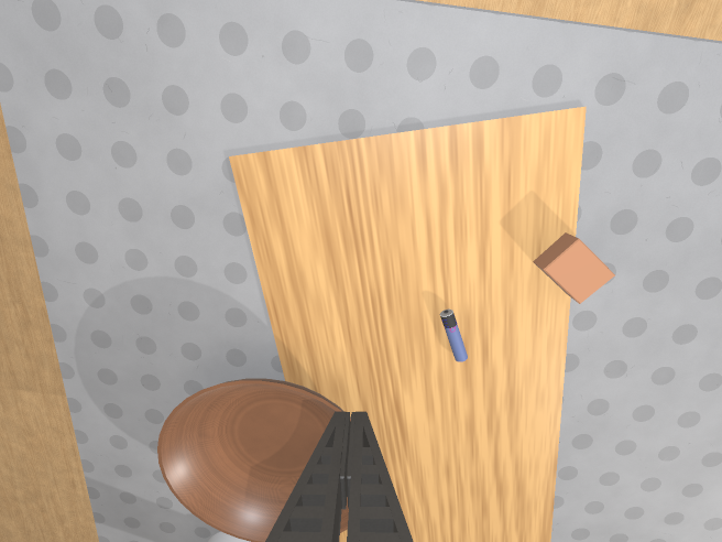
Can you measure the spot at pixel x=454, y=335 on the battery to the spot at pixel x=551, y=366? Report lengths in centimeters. 9.2 centimeters or so.
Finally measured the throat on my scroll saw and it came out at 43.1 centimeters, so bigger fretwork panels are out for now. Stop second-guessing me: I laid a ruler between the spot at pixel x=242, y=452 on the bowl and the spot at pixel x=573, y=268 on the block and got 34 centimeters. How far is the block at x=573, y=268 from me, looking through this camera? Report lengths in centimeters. The camera is 22.7 centimeters from the block at x=573, y=268.
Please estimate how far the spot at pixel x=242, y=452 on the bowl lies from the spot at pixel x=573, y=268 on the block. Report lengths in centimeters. Using the given value, 34 centimeters.
